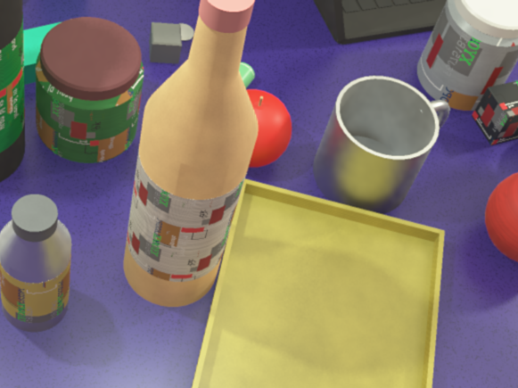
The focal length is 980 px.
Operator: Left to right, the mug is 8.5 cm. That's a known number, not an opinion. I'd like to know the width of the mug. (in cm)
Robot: You said it's 8.5 cm.
